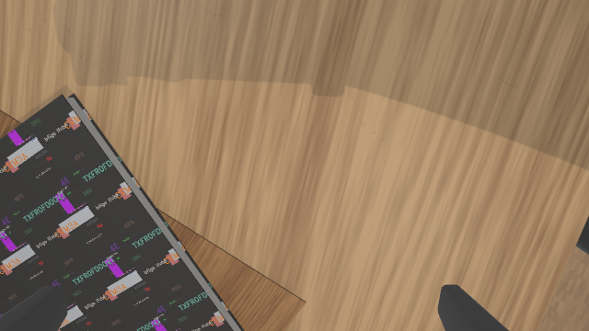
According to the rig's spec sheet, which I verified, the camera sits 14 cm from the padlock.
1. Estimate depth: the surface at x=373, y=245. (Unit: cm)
26.6
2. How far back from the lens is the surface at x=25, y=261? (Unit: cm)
27.2
